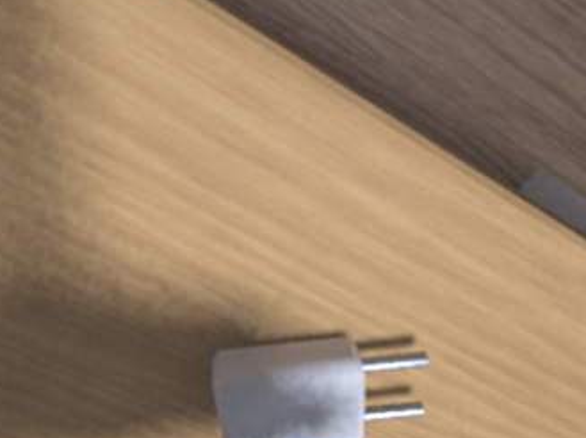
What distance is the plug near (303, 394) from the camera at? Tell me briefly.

Seen from the camera, the plug near (303, 394) lies at a depth of 139mm.

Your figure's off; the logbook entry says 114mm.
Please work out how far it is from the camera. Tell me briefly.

The distance from the camera to the plug near (303, 394) is 114mm.

